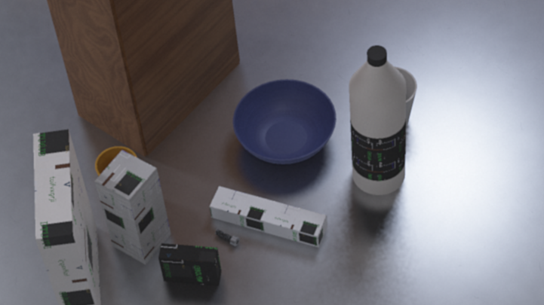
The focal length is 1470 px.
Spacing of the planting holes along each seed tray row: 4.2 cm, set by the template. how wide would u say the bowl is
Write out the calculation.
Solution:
Distance from the camera ≈ 249.3 cm
Edges: (233, 121), (335, 121)
Apparent size = 335 - 233 = 102 px
Actual size = distance from the camera · apparent size / focal length = 249.3 · 102 / 1470 = 17.3 cm
